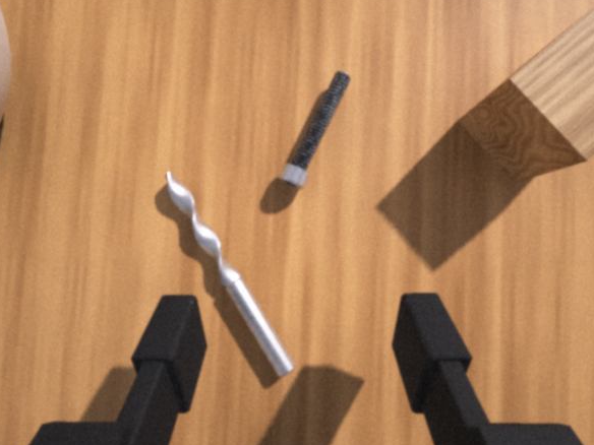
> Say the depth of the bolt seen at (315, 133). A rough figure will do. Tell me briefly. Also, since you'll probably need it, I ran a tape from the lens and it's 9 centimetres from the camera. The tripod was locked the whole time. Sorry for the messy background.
Using the given value, 9 centimetres.
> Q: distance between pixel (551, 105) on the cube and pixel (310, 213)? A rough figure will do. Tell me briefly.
Straight line: 6 centimetres.
